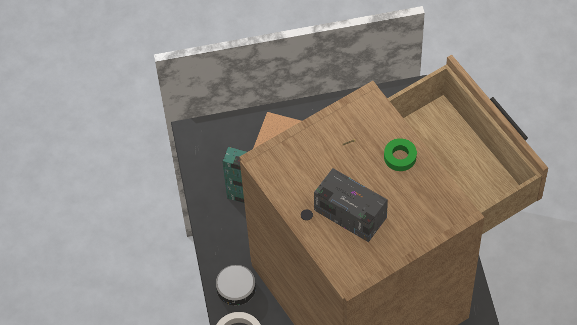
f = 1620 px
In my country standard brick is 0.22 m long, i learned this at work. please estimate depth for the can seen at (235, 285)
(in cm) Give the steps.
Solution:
Real span ≈ 8.5 cm
Edge pixels: (215, 285), (255, 285)
Apparent span = 255 - 215 = 40 px
Distance = focal length * real span / apparent span = 1620 * 8.5 / 40 = 344.2 cm
